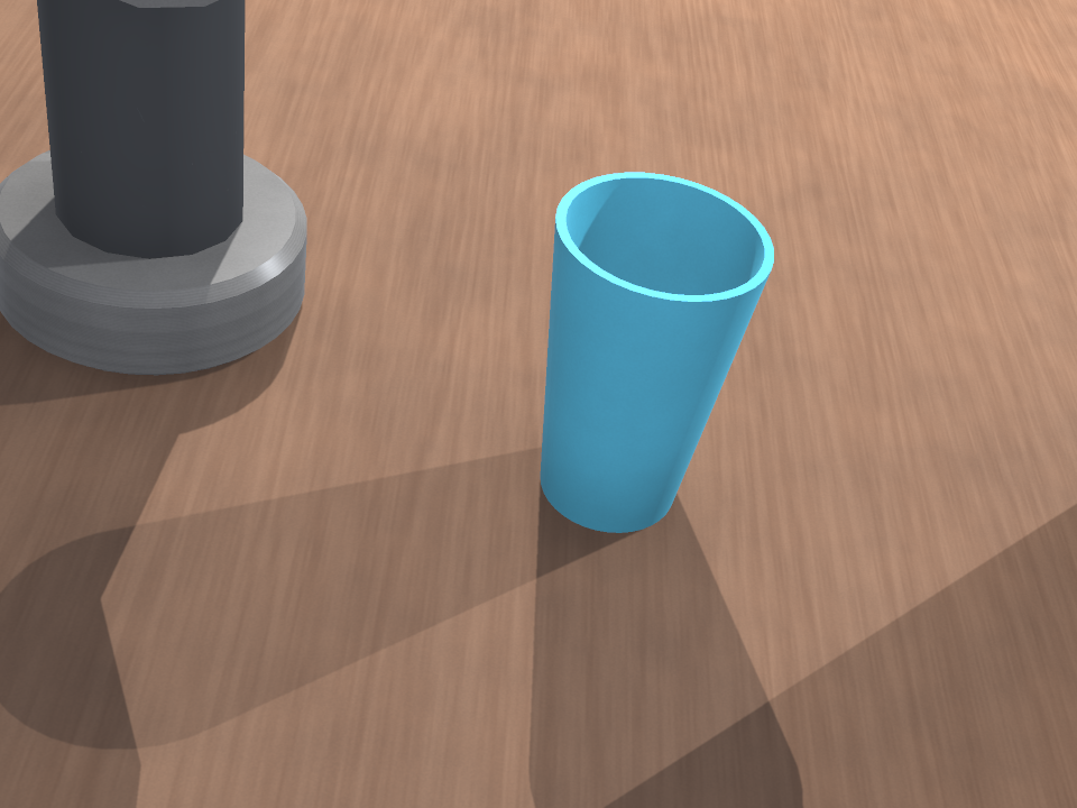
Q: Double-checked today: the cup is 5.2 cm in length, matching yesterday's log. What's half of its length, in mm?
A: 26mm
